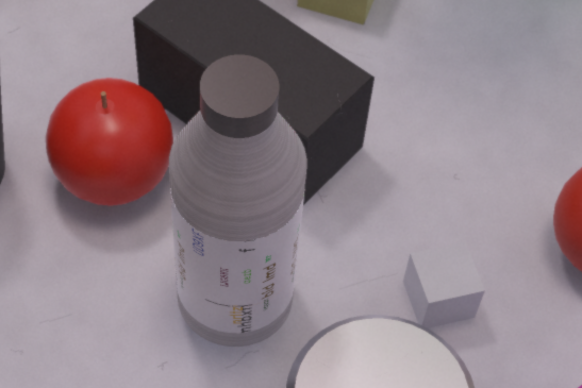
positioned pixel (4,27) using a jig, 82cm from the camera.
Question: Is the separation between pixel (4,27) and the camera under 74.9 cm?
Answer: No

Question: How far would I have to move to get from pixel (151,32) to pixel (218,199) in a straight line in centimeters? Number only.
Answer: 18.4

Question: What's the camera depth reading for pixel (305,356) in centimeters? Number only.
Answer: 65.7

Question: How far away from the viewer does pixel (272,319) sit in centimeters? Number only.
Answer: 69.1

